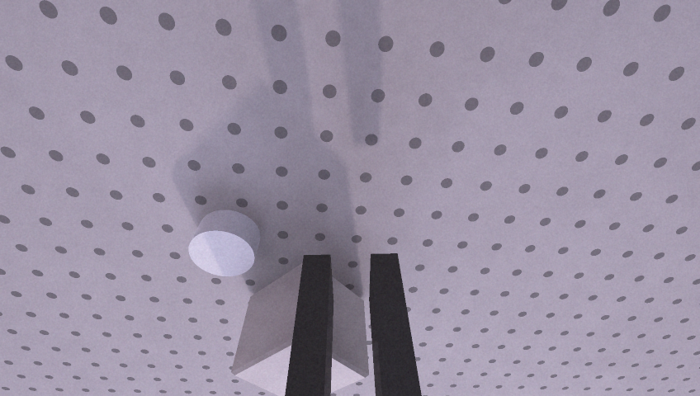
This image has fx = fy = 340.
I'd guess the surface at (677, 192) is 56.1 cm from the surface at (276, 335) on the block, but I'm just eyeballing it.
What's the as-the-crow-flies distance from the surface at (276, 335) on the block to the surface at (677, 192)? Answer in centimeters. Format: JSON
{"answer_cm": 16.3}
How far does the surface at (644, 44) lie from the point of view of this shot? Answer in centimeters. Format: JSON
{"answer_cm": 10}
